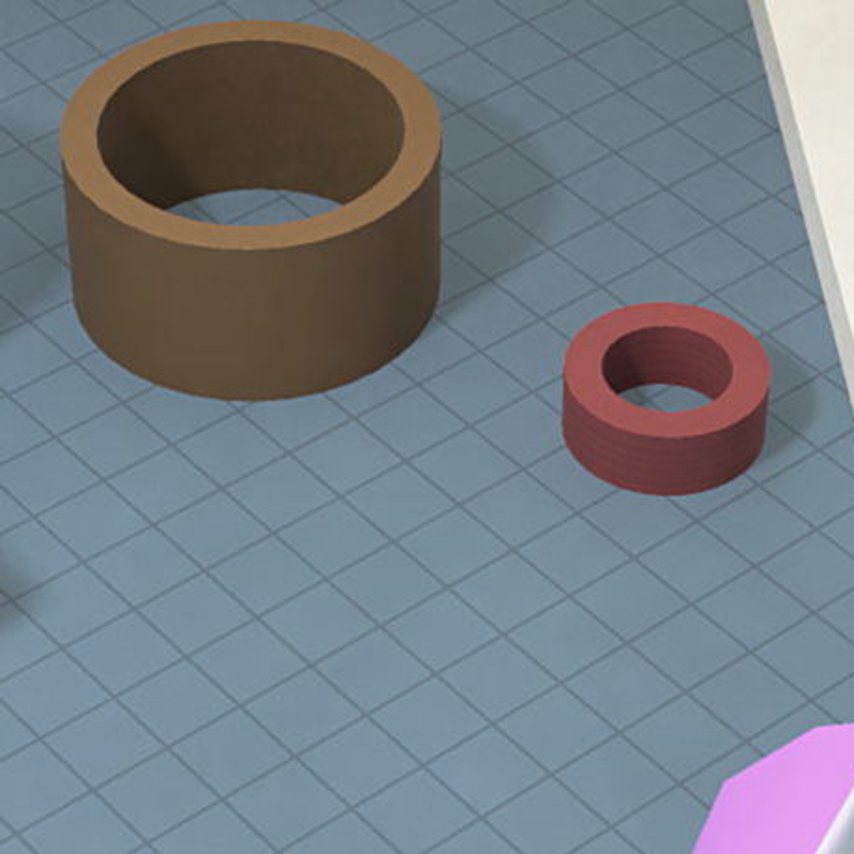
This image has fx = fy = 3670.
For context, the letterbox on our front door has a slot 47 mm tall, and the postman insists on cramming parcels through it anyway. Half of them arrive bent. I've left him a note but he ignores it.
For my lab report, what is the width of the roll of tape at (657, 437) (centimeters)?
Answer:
4.9 centimeters
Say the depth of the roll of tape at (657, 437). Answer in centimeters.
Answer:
87 centimeters
